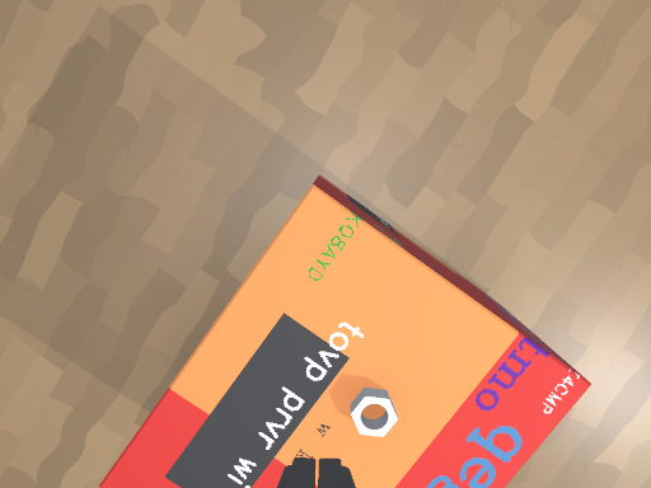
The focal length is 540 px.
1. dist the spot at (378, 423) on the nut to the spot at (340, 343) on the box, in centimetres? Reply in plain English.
That's roughly 2.8 cm.
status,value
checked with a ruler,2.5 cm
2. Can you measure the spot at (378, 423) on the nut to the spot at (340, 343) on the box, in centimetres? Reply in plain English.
2.5 cm
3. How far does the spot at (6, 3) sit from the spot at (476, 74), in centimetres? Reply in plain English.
Straight line: 19.3 cm.
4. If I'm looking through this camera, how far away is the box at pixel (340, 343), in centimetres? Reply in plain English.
It's 15.2 cm away.
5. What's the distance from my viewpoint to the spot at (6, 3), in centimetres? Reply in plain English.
The depth is 22 cm.
